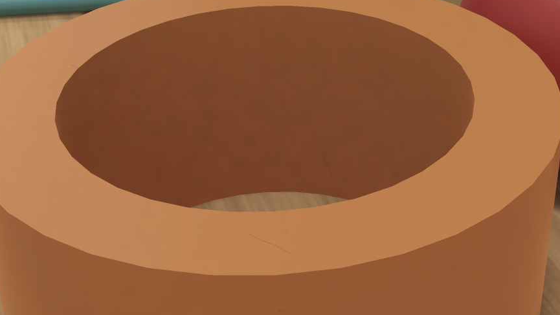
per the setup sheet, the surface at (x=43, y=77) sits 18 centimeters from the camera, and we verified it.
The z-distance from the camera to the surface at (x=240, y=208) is 22 centimeters.
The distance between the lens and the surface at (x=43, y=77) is 18 centimeters.
